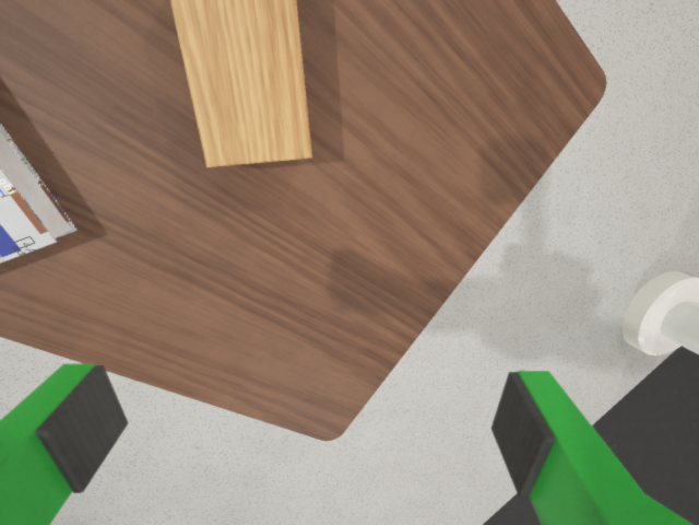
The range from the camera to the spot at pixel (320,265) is 24.4 centimetres.
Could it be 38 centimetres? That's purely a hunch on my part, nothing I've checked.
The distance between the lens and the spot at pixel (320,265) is 24.4 centimetres.
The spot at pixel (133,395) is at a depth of 24.2 centimetres.
